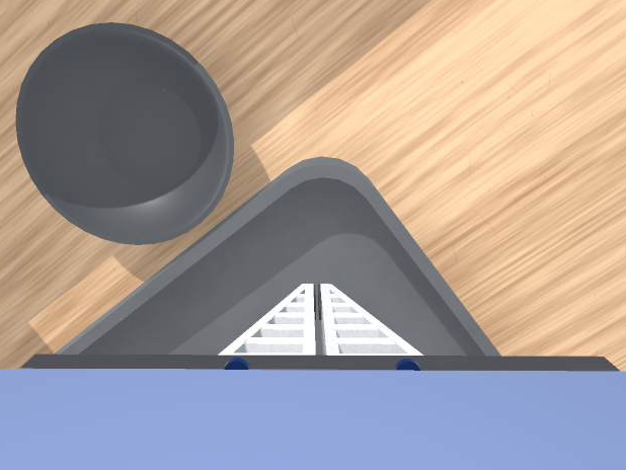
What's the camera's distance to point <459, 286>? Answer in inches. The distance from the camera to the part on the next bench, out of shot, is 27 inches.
Roughly 11.8 inches.
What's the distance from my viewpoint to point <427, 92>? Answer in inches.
That's 10.3 inches.
